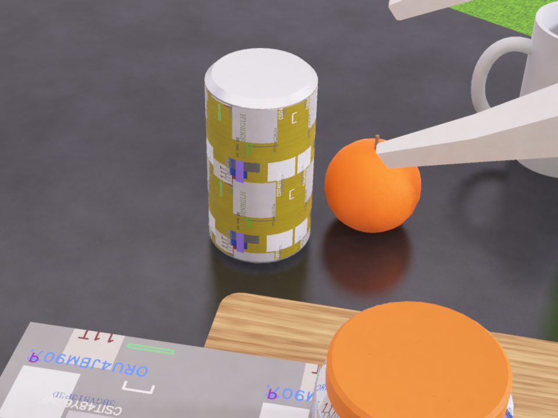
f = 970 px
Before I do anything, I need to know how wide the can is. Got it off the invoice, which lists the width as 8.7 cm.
8.7 cm.
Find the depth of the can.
About 75.9 cm.
